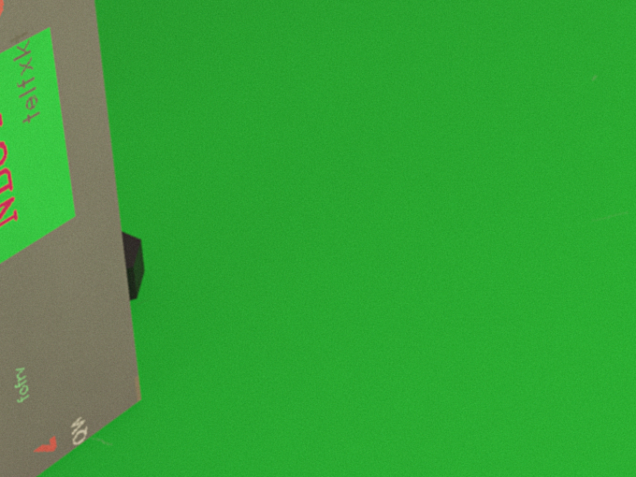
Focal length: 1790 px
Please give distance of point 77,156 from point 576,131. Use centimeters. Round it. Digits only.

18

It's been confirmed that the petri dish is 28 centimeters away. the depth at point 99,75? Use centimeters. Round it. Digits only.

36

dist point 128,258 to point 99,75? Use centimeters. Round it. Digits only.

9

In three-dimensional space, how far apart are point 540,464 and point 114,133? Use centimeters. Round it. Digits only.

17

